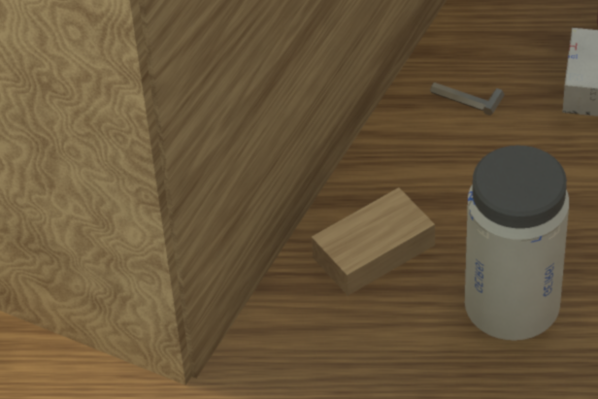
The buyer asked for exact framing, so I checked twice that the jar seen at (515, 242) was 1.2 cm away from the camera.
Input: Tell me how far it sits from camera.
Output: I think there's been a mix-up: it looks like 1.24 metres, not 1.2 cm.
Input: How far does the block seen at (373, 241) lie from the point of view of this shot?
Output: Looks like 1.35 metres.
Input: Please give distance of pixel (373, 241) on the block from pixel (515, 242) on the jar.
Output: Around 0.13 metres, point to point.
